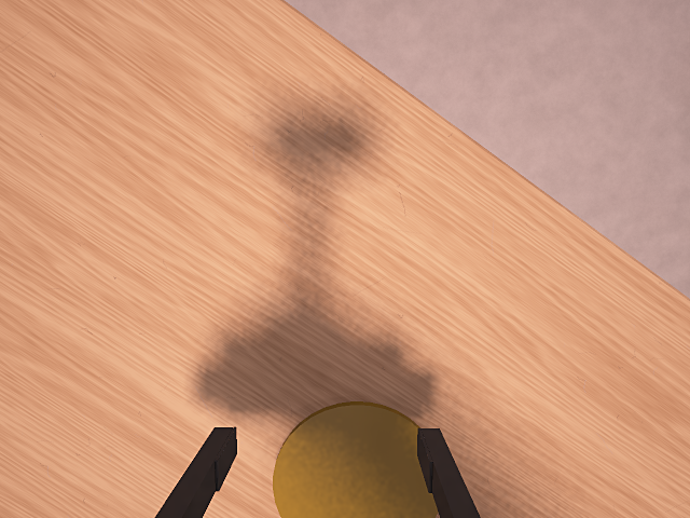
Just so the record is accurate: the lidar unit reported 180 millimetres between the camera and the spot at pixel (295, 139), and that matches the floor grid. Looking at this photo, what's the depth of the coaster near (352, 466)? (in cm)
about 19.5 centimetres
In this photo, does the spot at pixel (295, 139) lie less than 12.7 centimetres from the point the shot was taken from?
nope
